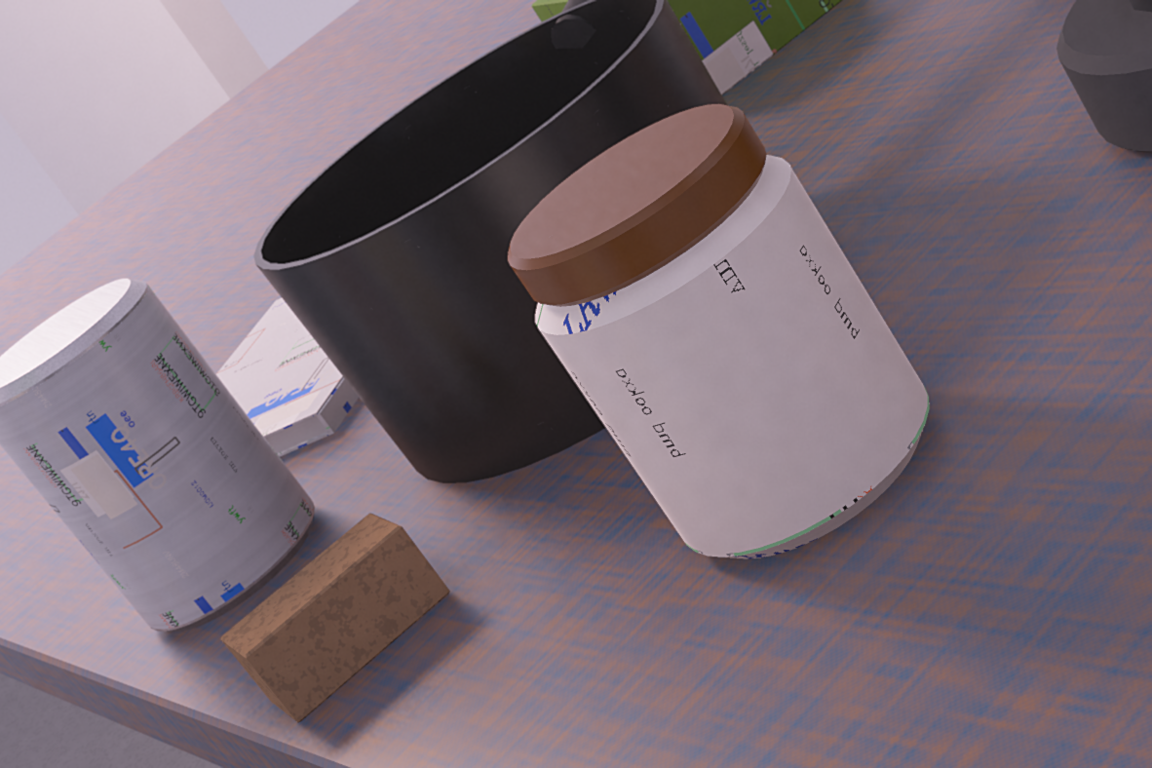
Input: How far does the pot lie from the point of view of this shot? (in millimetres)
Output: 640 millimeters
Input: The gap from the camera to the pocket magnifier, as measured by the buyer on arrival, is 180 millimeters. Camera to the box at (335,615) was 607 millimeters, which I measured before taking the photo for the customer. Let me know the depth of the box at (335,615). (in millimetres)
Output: 607 millimeters
